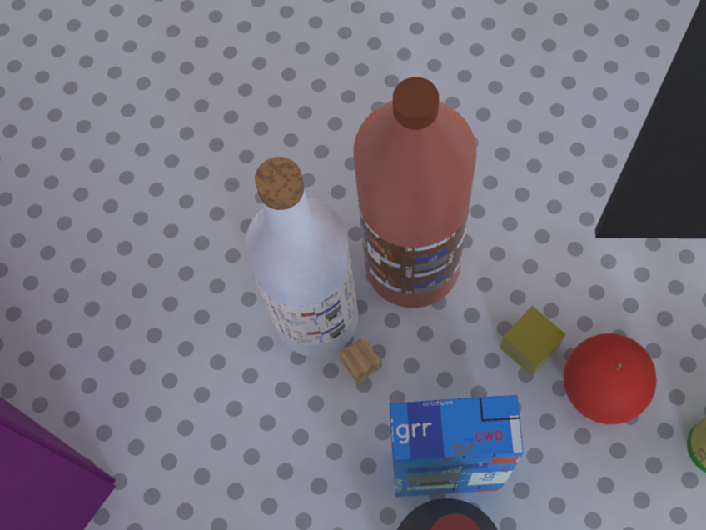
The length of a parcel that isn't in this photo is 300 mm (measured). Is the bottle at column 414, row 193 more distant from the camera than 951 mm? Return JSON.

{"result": false}

